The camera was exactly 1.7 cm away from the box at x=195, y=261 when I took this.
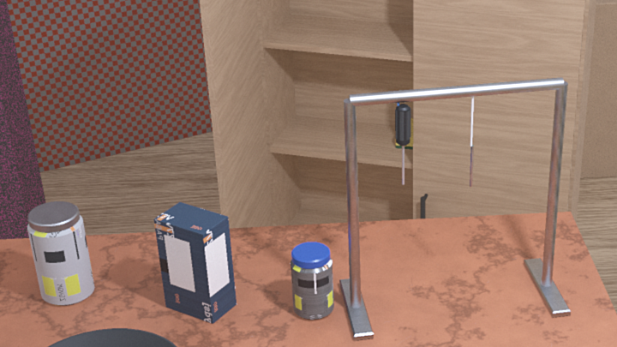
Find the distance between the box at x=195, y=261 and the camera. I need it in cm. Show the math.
1.7 cm can't be right, so I'll go by the picture.
Actual size ≈ 11.3 cm
Endpoints: (160, 266), (232, 259)
Apparent size = sqrt((232 - 160)^2 + (266 - 259)^2) = 72 px
Focal length ≈ 1110 px
Depth = focal length * actual size / apparent size = 1110 * 11.3 / 72 = 174.2 cm
